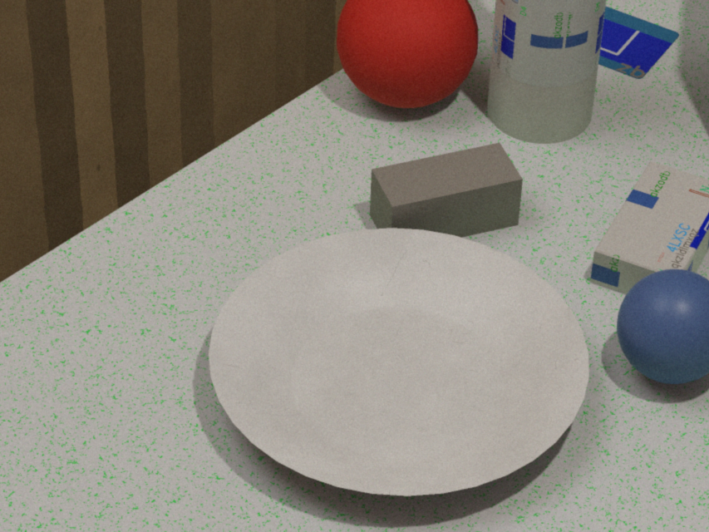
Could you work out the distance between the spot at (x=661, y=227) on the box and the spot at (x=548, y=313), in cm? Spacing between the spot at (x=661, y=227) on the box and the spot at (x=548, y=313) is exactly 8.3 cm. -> 8.3
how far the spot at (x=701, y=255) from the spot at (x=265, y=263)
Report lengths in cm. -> 21.4
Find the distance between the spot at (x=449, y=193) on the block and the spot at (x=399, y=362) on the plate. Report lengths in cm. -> 9.8
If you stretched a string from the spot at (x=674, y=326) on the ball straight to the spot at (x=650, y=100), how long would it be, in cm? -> 22.7
